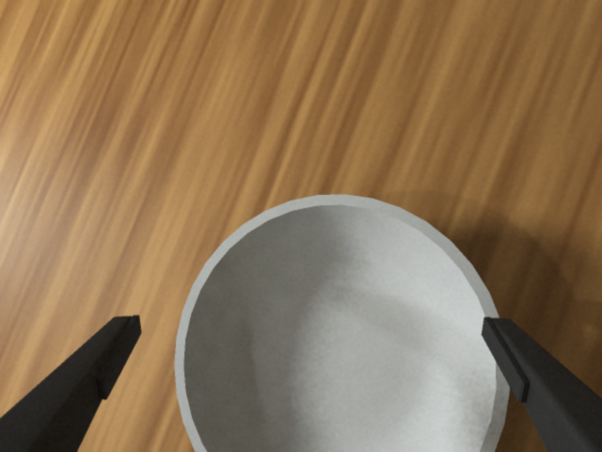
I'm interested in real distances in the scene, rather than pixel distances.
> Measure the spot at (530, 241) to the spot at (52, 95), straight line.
Estimated: 184 mm.
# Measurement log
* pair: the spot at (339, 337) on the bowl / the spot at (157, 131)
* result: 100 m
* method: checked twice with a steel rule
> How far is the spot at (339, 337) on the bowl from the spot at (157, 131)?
That 100 m doesn't fit this picture. I'd estimate 100 mm.
